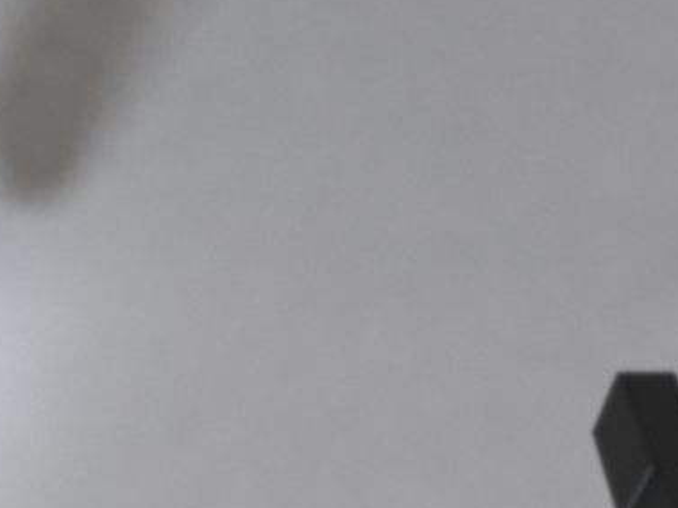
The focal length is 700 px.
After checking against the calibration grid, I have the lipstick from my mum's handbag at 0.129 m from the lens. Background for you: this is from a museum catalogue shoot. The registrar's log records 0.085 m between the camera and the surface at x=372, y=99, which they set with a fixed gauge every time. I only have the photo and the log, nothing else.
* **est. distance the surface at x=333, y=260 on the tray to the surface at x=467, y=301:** 0.022 m.
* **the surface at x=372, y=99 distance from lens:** 0.085 m.
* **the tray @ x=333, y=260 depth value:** 0.102 m.
